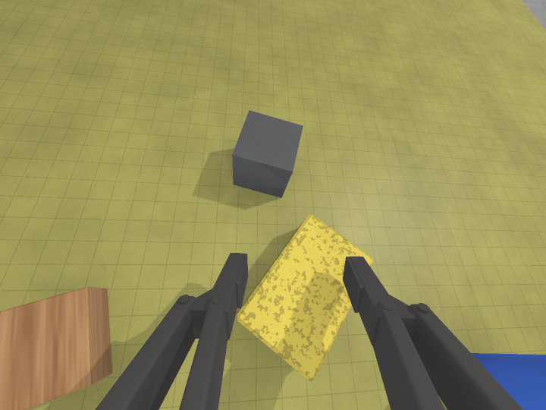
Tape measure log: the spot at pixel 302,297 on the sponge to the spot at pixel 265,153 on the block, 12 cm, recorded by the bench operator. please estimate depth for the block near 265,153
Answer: Approx. 19.6 cm
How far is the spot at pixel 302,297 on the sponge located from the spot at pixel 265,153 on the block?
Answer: 12 cm
